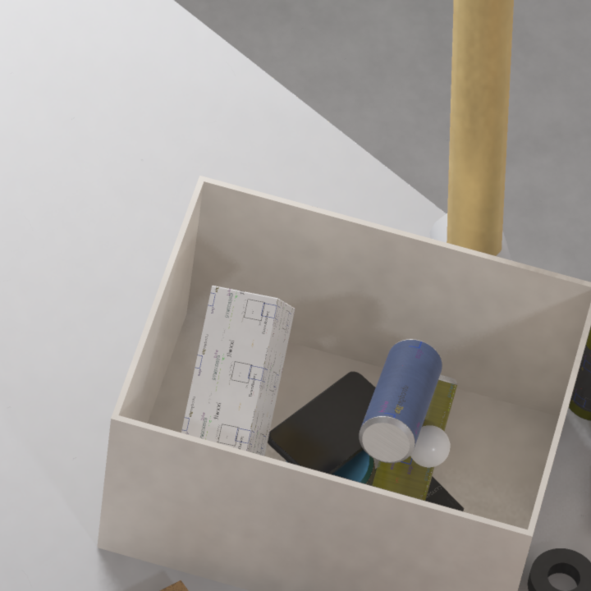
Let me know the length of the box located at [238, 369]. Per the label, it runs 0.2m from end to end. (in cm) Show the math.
True size ≈ 20.0 cm (as stated)
No estimate is needed, so the answer is 20.0 cm.
